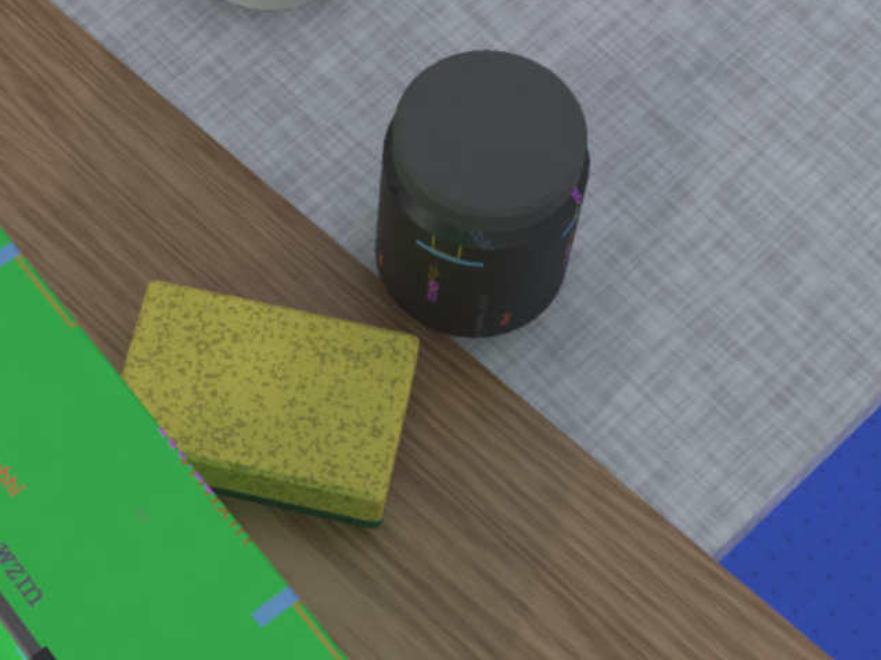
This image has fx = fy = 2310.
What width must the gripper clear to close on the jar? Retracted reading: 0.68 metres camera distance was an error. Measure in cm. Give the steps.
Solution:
Distance from the camera ≈ 80.8 cm
Opposite edges: (381, 169), (577, 217)
Apparent span = √((577 - 381)² + (217 - 169)²) = 202 px
Real span = distance from the camera × apparent span / focal length = 80.8 × 202 / 2310 = 7.1 cm
